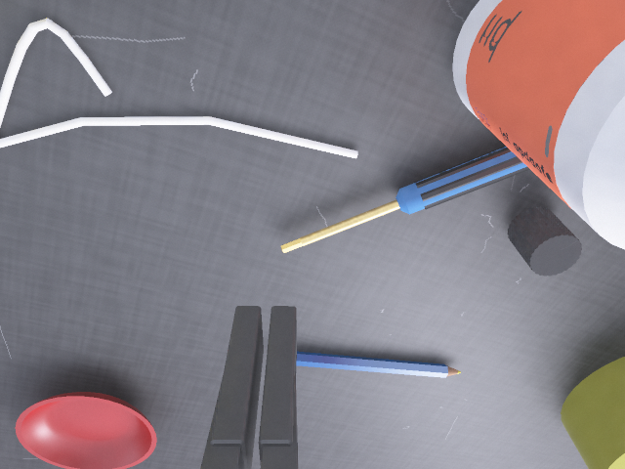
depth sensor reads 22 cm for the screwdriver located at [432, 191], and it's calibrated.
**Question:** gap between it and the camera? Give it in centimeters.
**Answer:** 22 cm

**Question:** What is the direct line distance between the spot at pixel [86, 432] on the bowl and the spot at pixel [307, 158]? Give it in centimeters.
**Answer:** 26.2 cm

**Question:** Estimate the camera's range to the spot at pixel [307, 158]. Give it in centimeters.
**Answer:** 22.1 cm

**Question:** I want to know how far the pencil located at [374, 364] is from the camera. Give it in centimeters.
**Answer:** 30.1 cm

